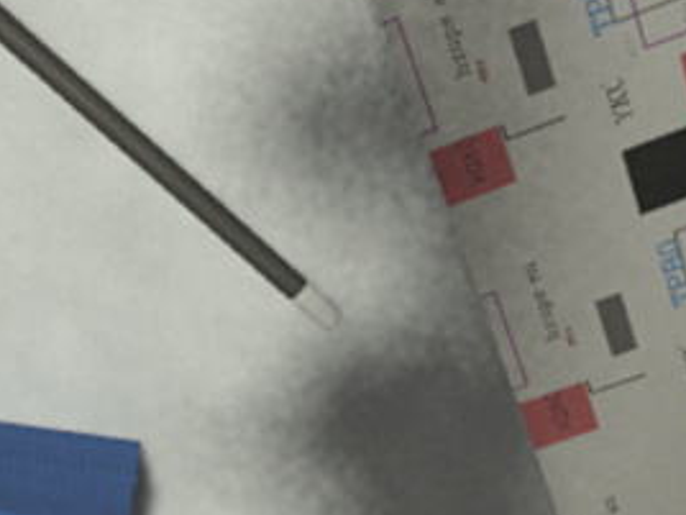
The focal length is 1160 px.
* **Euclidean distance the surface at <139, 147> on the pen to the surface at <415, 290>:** 4 inches
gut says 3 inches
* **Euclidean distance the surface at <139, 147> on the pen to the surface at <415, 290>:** 4 inches
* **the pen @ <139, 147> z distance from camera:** 12 inches
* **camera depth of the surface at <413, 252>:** 13 inches
